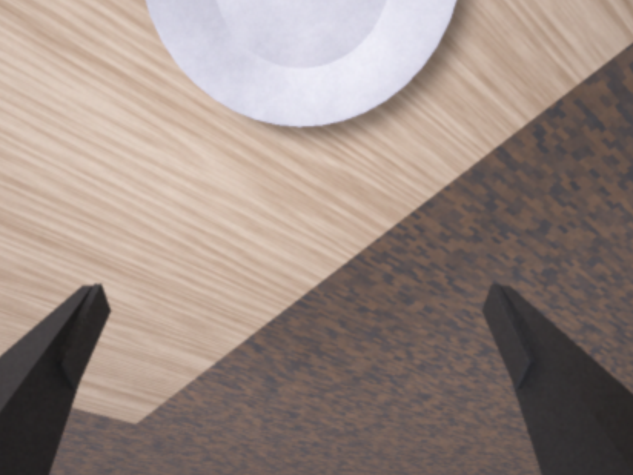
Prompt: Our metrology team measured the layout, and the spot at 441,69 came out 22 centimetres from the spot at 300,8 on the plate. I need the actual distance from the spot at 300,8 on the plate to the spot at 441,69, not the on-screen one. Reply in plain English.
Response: The stated value is 22 centimetres.

